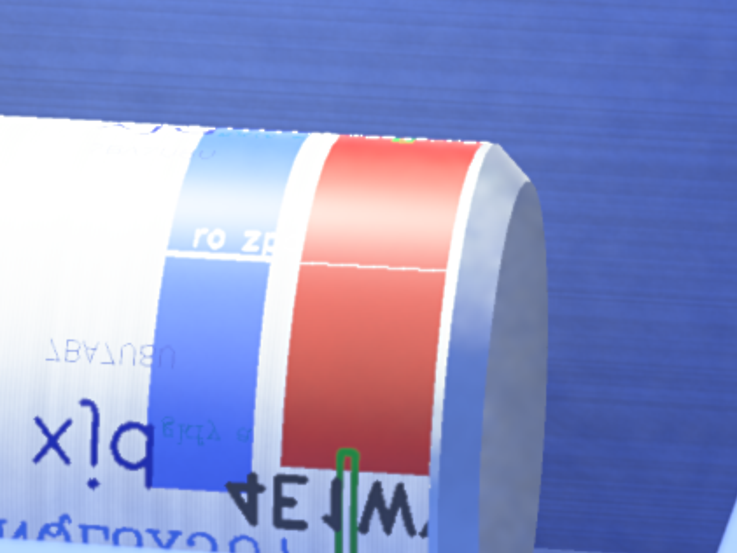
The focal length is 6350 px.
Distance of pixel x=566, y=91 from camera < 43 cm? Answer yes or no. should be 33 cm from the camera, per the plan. No
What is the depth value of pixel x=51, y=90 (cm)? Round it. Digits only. 79
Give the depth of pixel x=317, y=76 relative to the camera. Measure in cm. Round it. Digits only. 79
